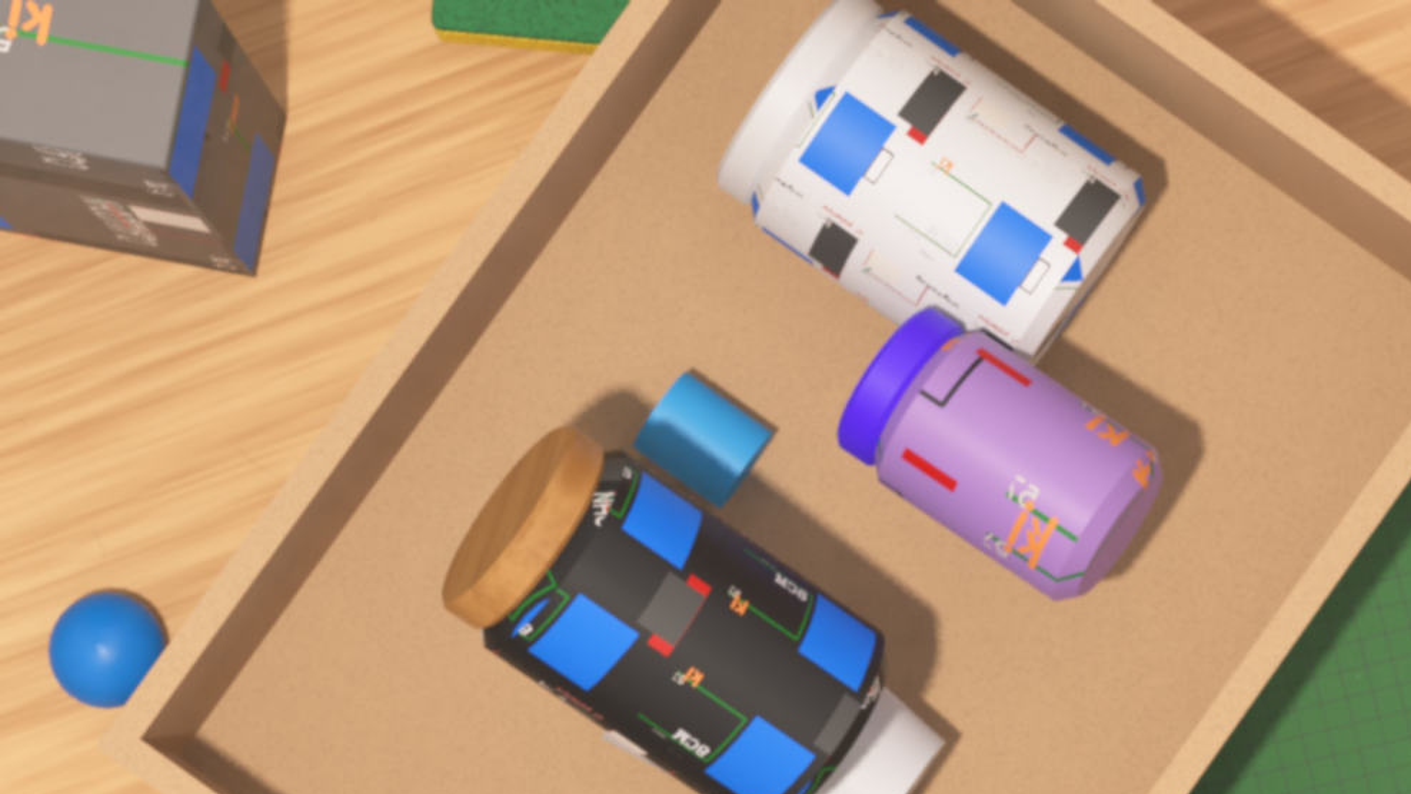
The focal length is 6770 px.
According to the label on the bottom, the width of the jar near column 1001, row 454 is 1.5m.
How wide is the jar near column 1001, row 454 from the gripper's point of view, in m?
1.5m can't be right. It looks like about 0.06m.

